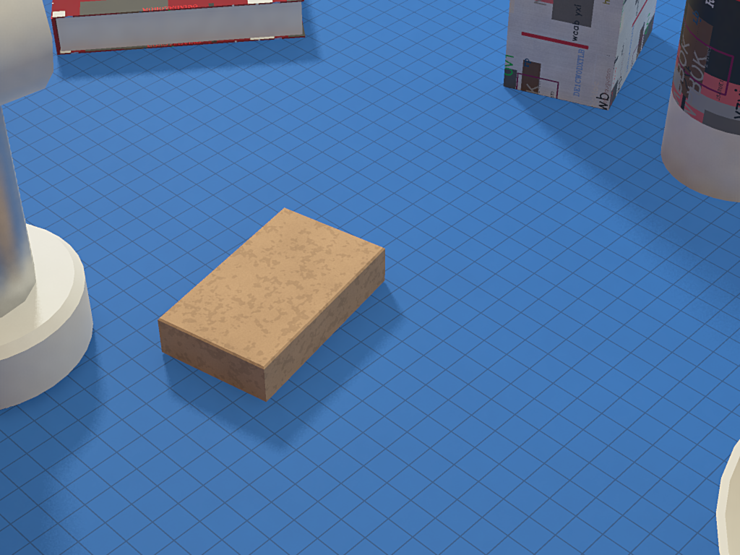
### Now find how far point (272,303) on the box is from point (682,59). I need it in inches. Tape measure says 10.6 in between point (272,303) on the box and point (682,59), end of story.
10.6 in

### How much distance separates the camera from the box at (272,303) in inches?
26.3 in

